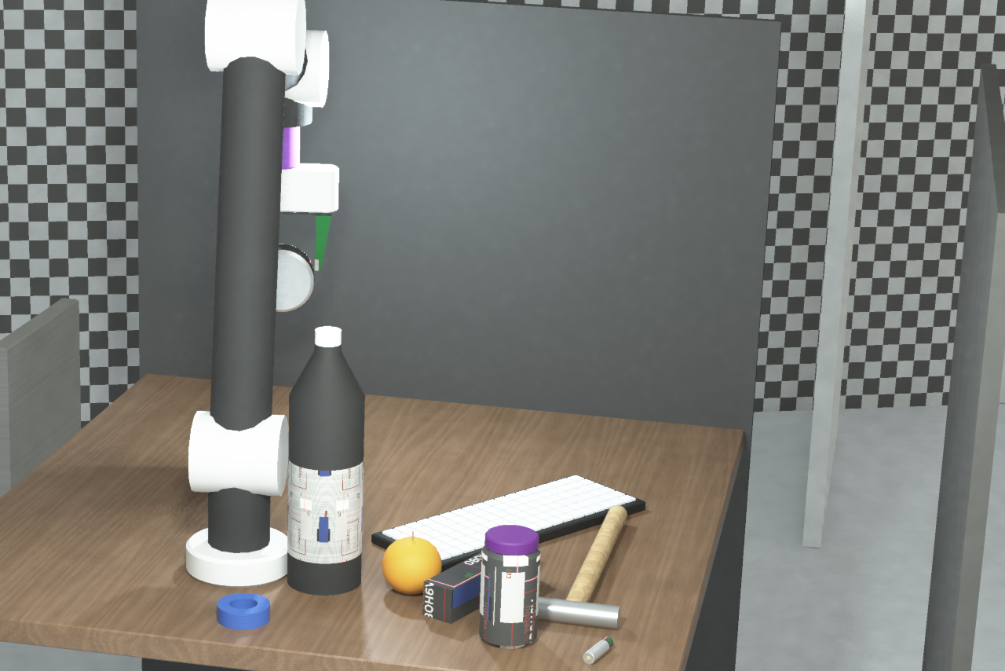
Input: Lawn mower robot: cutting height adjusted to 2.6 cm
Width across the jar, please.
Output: 6 cm, roughly.
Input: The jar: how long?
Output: Estimated 14 cm.
